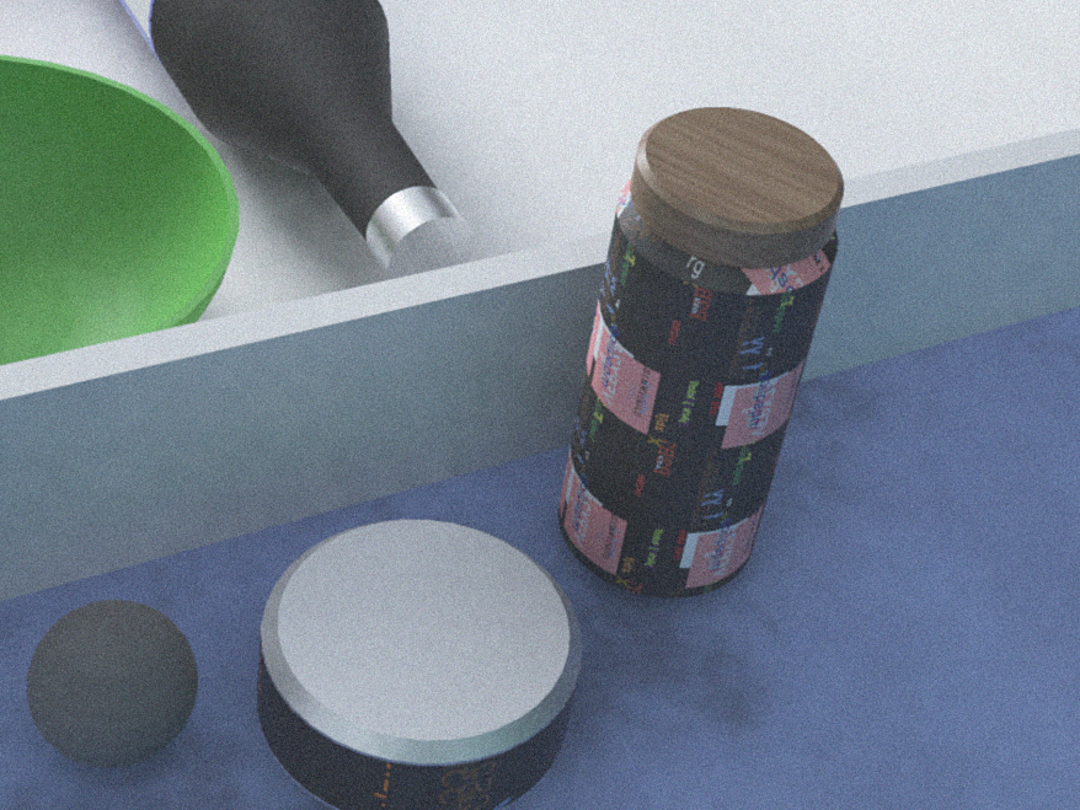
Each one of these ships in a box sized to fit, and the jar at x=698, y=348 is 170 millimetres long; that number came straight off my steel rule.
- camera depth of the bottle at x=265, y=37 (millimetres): 799
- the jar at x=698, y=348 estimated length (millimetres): 170
